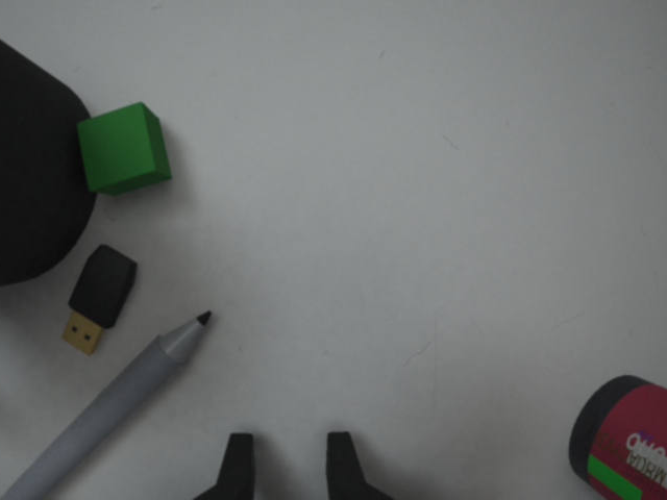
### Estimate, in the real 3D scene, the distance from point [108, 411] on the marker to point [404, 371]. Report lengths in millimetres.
99 mm

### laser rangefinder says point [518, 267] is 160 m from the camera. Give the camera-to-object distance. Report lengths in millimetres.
160 m can't be right. It looks like about 155 mm.

